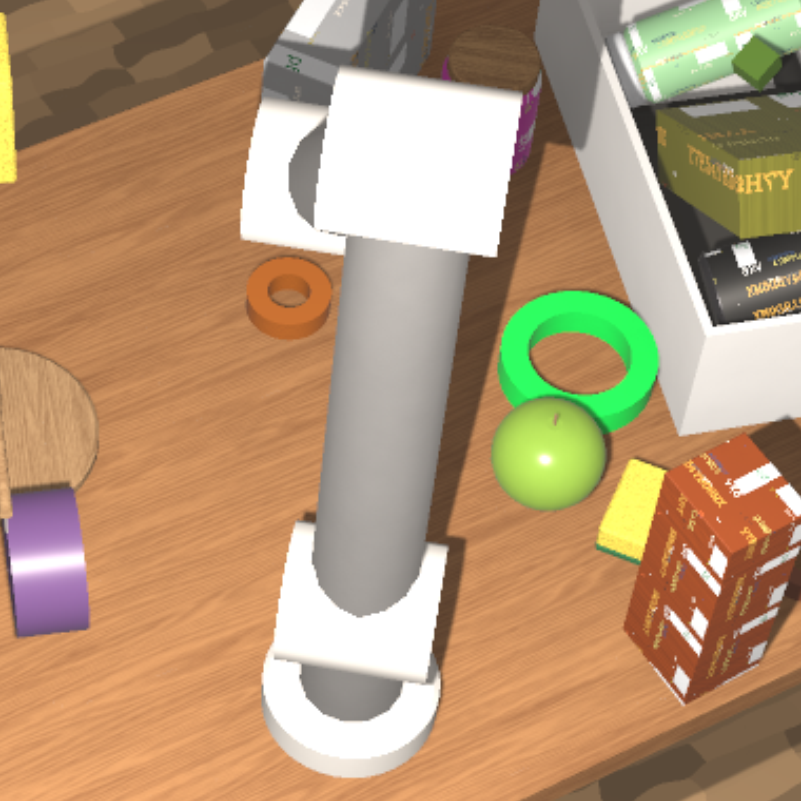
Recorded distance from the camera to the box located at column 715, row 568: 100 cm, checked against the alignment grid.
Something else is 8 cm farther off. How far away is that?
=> That would be 108 cm.
